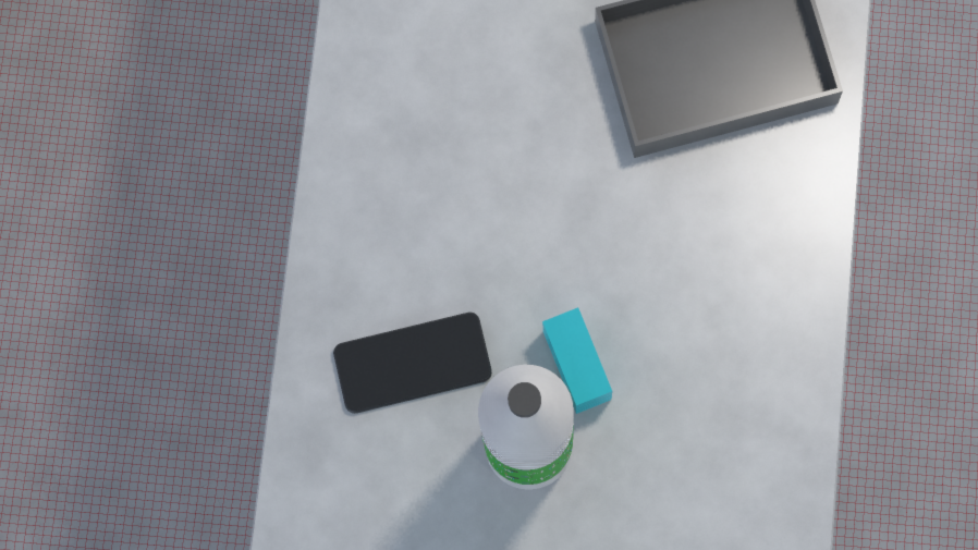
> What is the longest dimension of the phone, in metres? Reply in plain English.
Along its longest axis, the phone measures 0.15 m.
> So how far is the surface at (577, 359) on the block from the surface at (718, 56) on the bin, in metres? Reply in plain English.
A straight line from the surface at (577, 359) on the block to the surface at (718, 56) on the bin would be 0.37 m long.
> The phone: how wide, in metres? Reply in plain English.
The true width of the phone is 0.07 m.
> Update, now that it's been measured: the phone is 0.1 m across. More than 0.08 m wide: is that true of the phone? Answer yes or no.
Yes.
